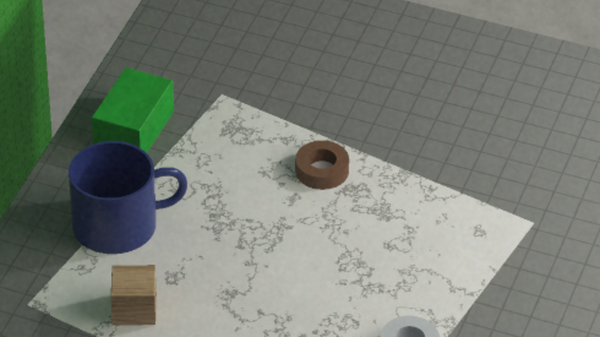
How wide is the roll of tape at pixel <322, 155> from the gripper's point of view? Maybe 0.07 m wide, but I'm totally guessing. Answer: about 0.06 m
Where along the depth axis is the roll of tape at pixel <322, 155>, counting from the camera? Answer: about 3.12 m
